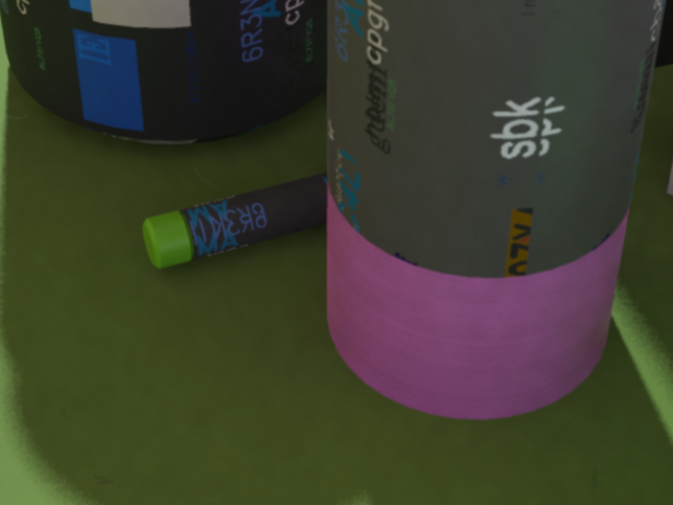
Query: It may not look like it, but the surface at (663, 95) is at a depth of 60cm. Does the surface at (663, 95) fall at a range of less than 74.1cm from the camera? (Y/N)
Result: Y.
